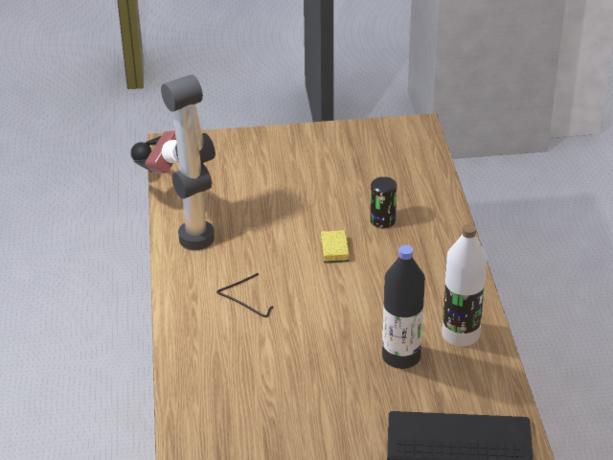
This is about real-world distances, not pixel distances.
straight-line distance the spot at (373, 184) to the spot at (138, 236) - 4.4 ft
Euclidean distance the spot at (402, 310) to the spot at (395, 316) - 0.1 ft
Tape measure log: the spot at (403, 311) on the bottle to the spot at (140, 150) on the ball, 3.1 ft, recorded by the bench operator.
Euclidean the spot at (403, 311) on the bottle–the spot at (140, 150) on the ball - 3.1 ft
